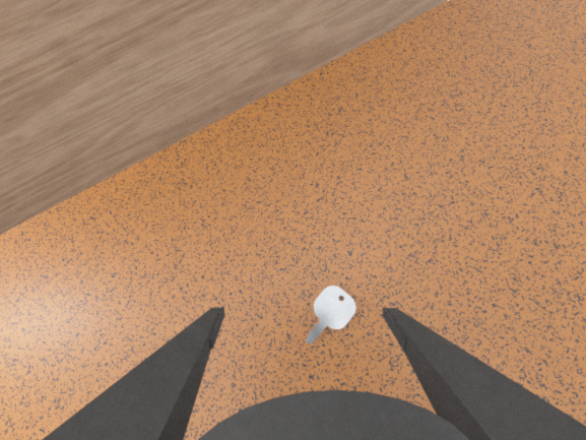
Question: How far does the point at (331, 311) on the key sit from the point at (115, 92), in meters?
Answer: ~0.361 metres

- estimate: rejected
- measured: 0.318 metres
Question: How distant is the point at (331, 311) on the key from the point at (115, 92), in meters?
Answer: I get 0.318 metres.

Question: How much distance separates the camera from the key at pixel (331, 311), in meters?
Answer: It's 0.167 metres away.

